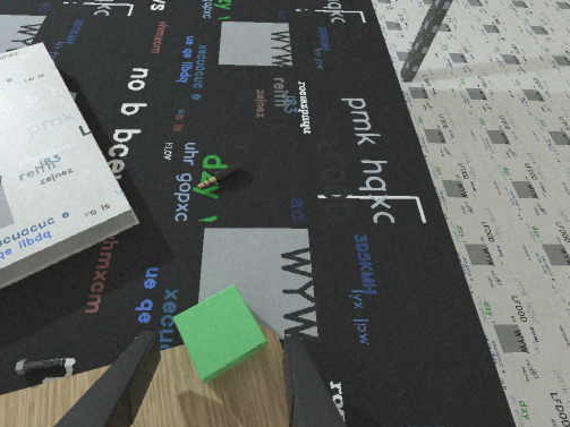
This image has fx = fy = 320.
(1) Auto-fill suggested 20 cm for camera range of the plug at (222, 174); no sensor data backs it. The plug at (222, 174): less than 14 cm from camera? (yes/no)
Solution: no
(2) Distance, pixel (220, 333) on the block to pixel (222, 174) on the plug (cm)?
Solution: 11 cm
